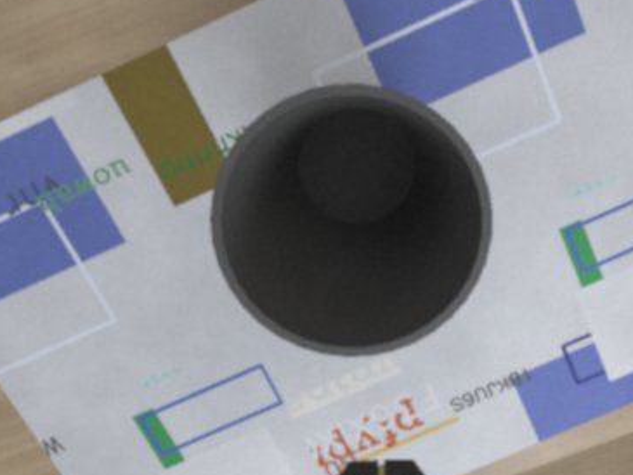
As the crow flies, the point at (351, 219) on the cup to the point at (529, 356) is 4.3 inches.
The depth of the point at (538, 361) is 12.8 inches.
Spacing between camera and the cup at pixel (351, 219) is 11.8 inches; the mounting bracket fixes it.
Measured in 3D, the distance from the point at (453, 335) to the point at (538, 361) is 1.7 inches.
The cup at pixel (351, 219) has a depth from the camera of 11.8 inches.
